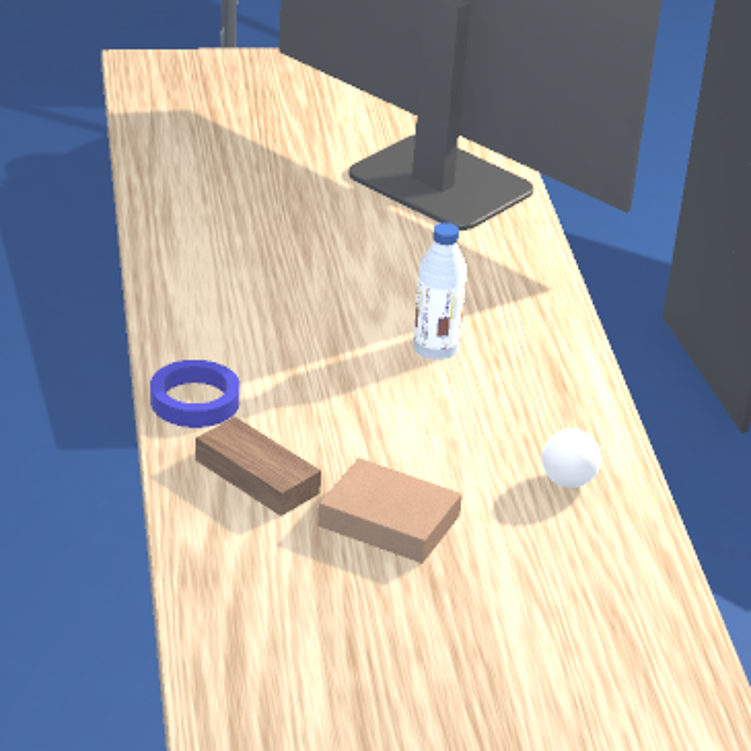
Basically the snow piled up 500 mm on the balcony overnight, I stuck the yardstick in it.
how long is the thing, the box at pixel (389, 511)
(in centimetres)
14 centimetres
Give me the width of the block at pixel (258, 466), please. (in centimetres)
7 centimetres
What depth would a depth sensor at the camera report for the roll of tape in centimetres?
245 centimetres
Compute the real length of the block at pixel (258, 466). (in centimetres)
14 centimetres
